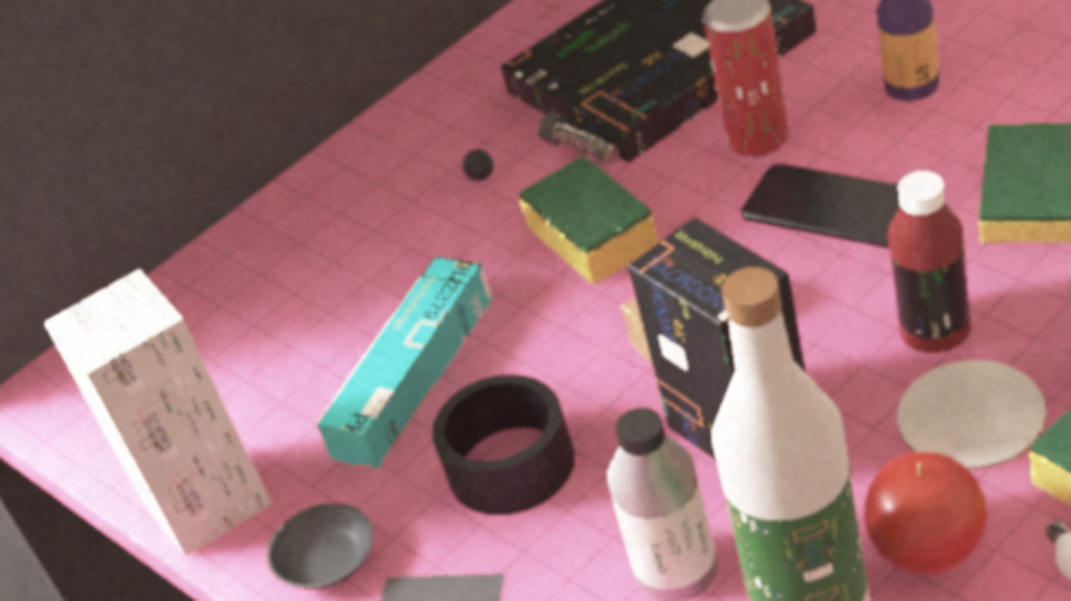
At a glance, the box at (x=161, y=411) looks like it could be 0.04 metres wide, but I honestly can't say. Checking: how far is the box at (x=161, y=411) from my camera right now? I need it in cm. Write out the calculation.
True size ≈ 7.7 cm
Edge pixels: (112, 441), (214, 384)
Apparent size = sqrt((214 - 112)^2 + (441 - 384)^2) = 117 px
Focal length ≈ 1930 px
Depth = focal length * true size / apparent size = 1930 * 7.7 / 117 = 127.0 cm
